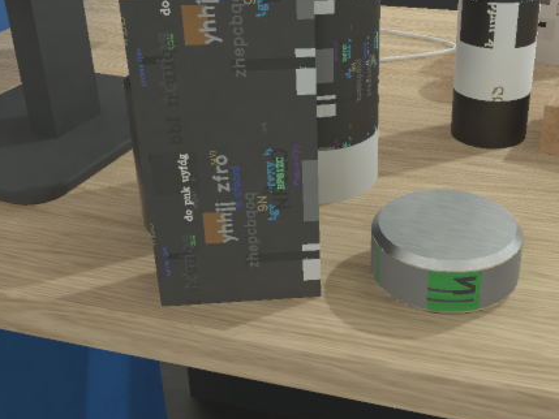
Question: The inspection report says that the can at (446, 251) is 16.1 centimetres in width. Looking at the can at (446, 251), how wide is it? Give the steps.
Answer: Actual size ≈ 16.1 cm (given)
So the width is 16.1 cm.
